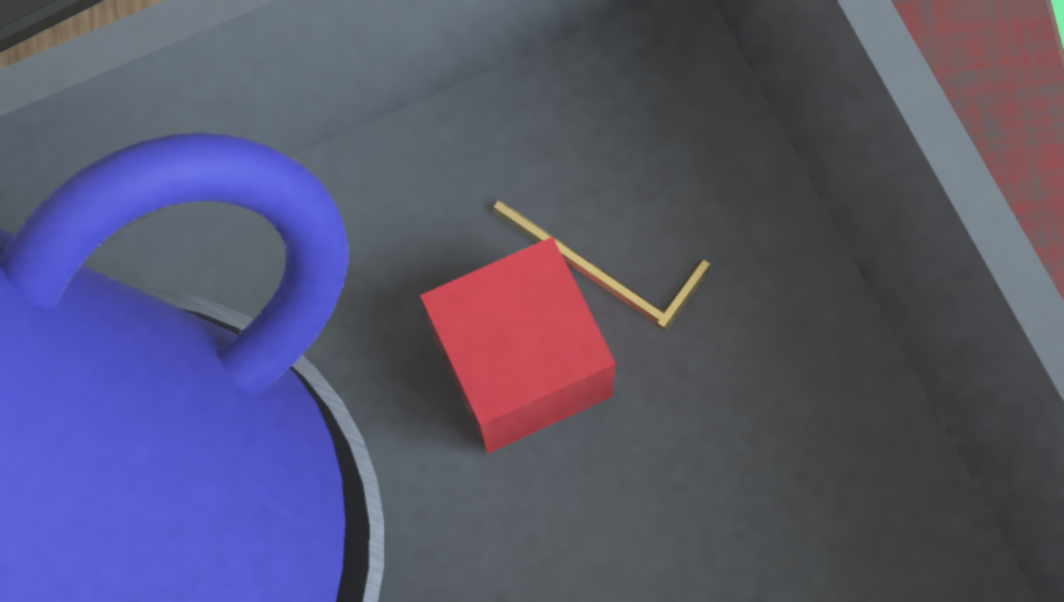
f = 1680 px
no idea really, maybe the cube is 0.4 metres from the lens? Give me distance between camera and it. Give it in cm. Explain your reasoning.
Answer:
True size ~ 3.1 cm
Endpoints: (452, 375), (589, 312)
Size in pixels = sqrt((589 - 452)**2 + (375 - 312)**2) = 151 px
Depth = focal length * true size / size in pixels = 1680 * 3.1 / 151 = 34.5 cm
